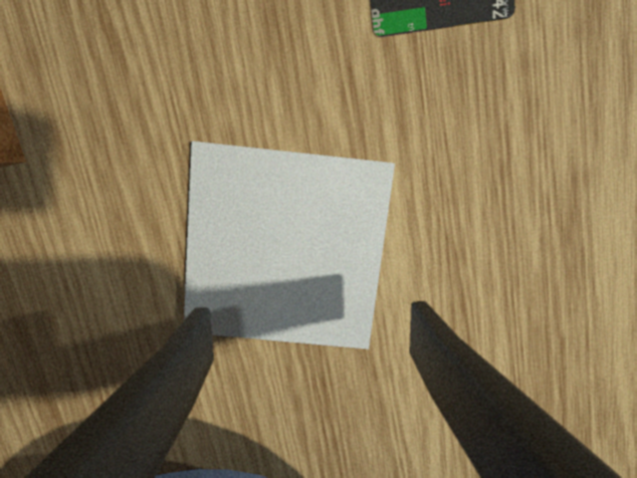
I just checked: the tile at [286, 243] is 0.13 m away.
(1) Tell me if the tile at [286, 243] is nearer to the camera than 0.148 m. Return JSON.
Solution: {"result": true}
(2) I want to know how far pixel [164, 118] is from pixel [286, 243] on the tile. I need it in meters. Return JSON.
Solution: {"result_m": 0.054}
